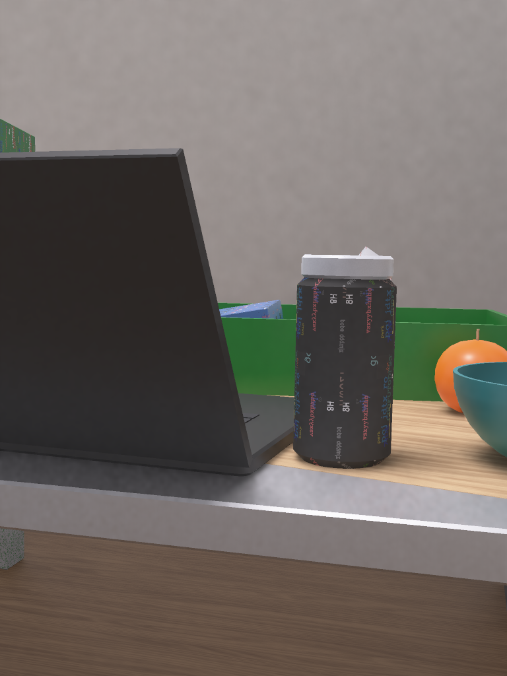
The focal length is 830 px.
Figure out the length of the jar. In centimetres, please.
around 14 centimetres

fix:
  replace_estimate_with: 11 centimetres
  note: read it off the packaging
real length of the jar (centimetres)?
11 centimetres end to end.

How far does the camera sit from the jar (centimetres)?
42 centimetres from the camera.

